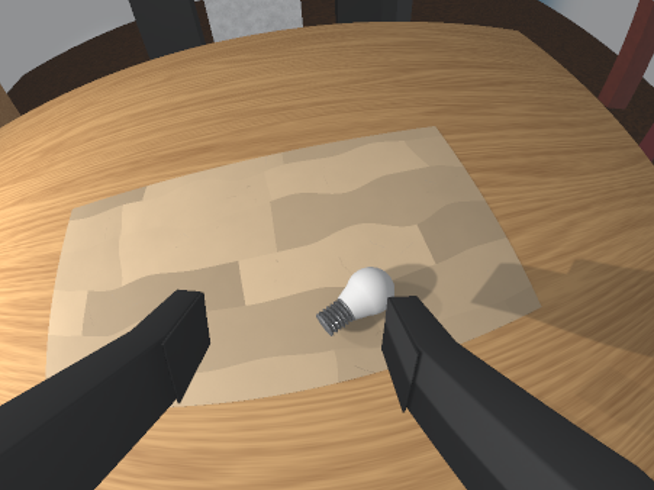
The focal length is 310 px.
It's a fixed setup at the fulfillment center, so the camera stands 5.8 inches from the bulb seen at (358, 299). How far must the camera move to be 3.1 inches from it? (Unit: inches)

2.7 inches

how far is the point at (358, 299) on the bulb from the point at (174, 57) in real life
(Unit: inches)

about 16.4 inches

